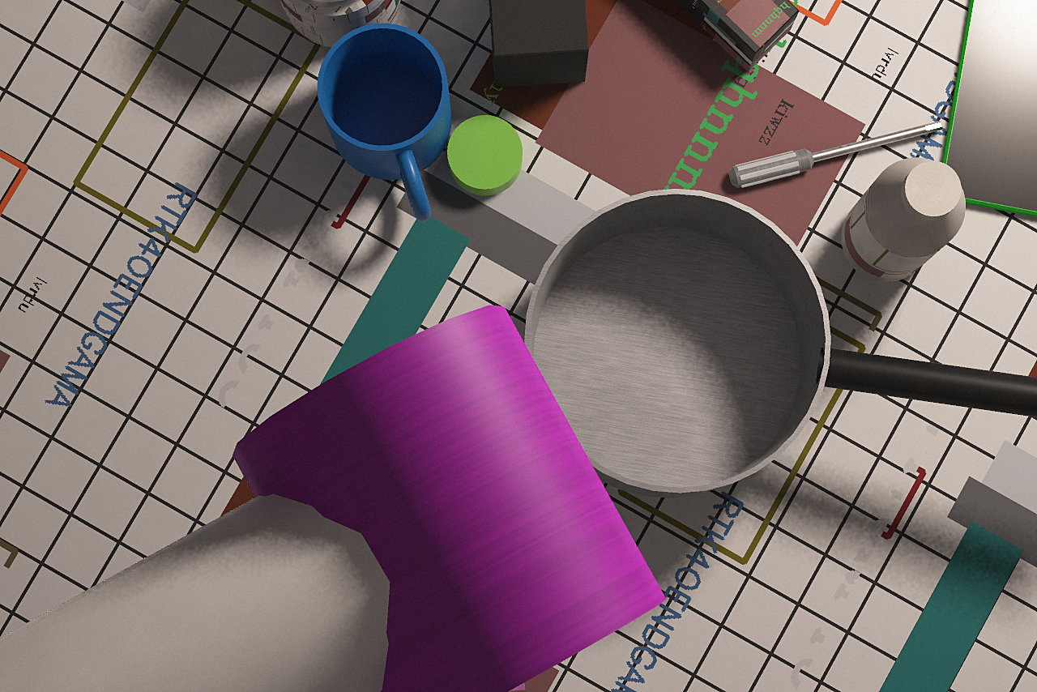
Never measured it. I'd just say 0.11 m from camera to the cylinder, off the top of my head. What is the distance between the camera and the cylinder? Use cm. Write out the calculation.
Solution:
True size ≈ 4.4 cm
Endpoints: (447, 155), (522, 155)
Size in the image = 522 - 447 = 75 px
Focal length ≈ 2250 px
Depth = focal length * true size / size in the image = 2250 * 4.4 / 75 = 132.0 cm
